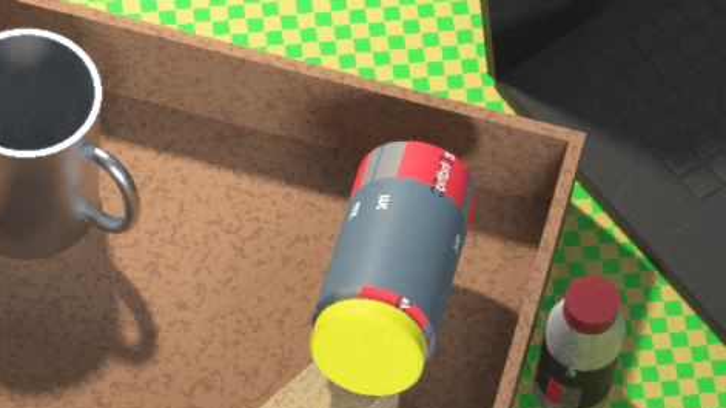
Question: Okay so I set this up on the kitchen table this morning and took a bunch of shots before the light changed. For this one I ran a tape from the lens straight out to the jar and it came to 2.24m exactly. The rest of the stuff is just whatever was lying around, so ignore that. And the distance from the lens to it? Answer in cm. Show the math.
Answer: Depth = 224.0 cm (given)
So the depth is 224.0 cm.
